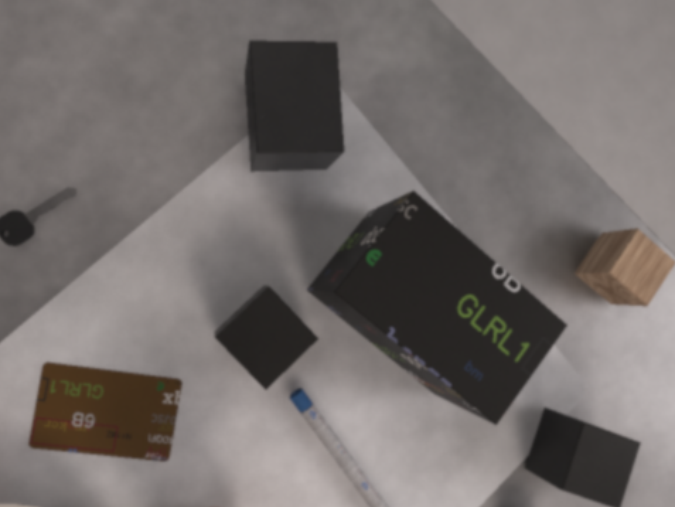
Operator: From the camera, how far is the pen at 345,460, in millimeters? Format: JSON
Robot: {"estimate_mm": 379}
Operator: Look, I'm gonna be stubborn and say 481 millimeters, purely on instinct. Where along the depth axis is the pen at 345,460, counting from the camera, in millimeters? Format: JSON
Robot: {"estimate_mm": 379}
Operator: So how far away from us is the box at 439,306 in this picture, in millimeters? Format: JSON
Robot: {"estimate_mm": 311}
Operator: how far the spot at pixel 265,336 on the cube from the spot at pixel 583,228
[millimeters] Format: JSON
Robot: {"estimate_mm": 258}
